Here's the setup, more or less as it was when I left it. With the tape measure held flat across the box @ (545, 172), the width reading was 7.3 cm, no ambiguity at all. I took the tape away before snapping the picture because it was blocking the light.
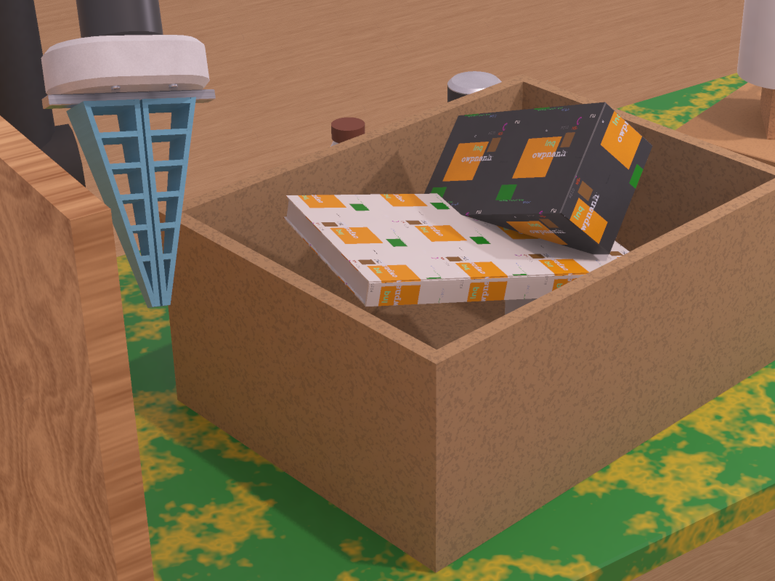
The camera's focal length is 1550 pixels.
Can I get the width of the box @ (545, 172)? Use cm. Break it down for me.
Physical span ~ 7.3 cm, as given
No estimate is needed, so the answer is 7.3 cm.
